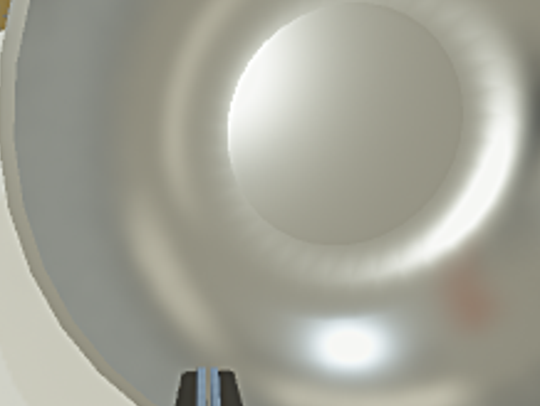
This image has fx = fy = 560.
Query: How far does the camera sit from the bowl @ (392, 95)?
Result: 0.15m.
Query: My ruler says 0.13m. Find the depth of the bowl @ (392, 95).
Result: 0.13m.
